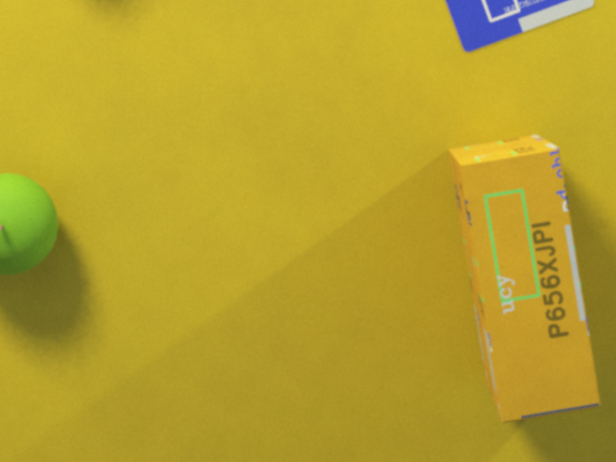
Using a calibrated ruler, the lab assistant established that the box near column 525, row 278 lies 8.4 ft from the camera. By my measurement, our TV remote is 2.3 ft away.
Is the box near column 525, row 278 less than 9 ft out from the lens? yes
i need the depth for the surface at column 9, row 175 The camera is separated from the surface at column 9, row 175 by 9.2 ft.
